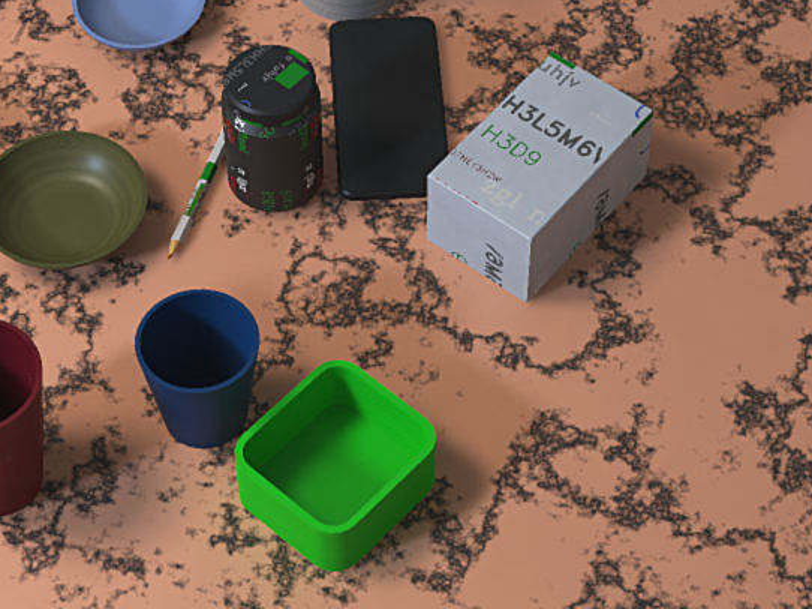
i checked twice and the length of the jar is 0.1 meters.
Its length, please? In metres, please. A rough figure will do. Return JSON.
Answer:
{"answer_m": 0.1}
